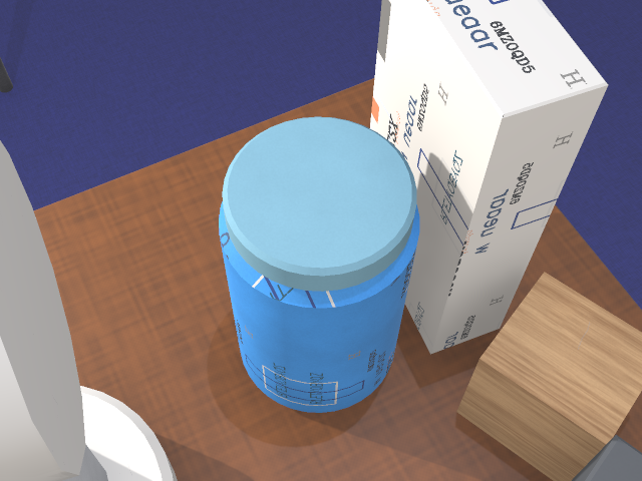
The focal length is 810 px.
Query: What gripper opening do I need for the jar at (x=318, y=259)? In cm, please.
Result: I'd say 7 centimetres.
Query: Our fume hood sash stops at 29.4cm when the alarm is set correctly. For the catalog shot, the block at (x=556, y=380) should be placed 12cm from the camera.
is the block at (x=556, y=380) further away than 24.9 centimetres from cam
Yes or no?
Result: yes
